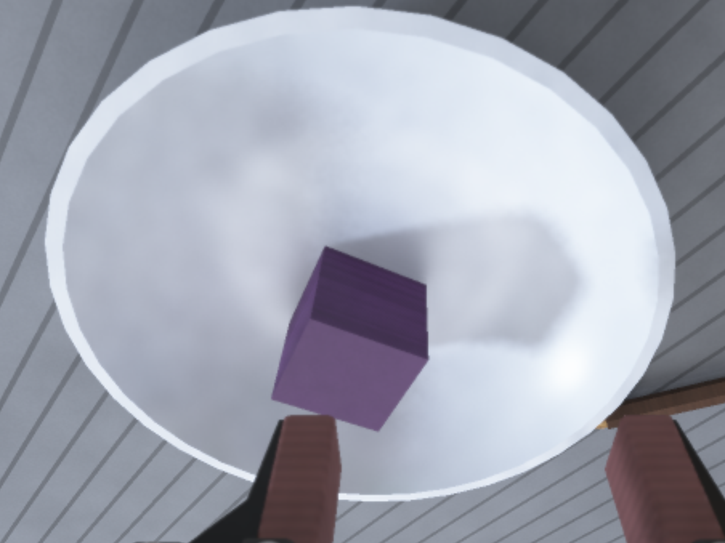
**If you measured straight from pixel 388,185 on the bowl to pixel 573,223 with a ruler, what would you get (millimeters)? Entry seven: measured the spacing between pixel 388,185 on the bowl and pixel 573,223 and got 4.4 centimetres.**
44mm

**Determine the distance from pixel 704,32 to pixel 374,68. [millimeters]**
around 70mm

